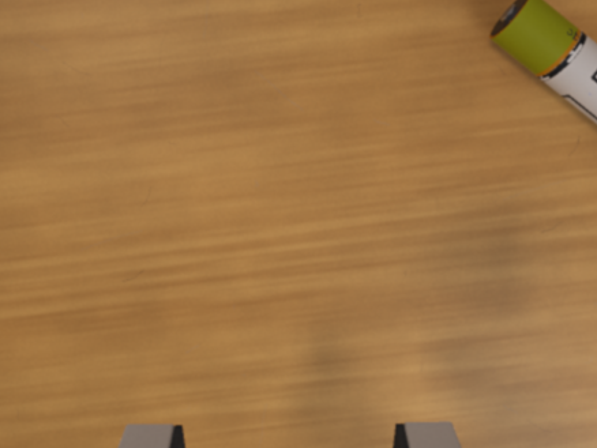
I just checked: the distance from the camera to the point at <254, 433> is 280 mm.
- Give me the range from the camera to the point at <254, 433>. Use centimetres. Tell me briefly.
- It's 28cm, as stated.
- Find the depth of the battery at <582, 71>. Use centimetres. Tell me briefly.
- The depth is 23.3cm.
